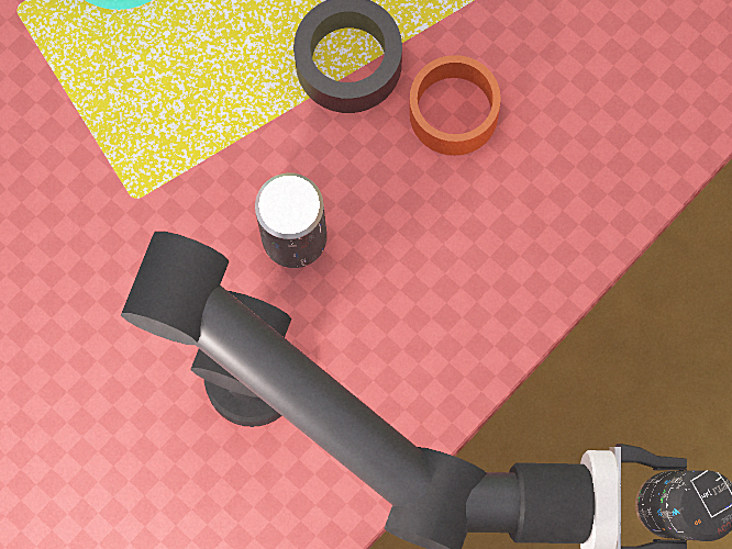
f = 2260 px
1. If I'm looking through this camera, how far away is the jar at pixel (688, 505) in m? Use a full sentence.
The z-distance from the camera to the jar at pixel (688, 505) is 1.98 metres.
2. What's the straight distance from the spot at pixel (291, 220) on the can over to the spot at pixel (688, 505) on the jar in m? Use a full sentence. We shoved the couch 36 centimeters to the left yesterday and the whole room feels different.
In the real scene, the spot at pixel (291, 220) on the can and the spot at pixel (688, 505) on the jar are separated by 0.47 metres, point to point.
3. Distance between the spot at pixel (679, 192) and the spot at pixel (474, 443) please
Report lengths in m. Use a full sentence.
The vector from the spot at pixel (679, 192) to the spot at pixel (474, 443) has a length of 0.71 metres.
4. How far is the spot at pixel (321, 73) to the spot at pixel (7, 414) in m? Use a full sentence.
A string stretched from the spot at pixel (321, 73) to the spot at pixel (7, 414) would measure 0.46 metres.
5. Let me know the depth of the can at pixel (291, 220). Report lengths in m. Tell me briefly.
The depth of the can at pixel (291, 220) is 2.16 metres.
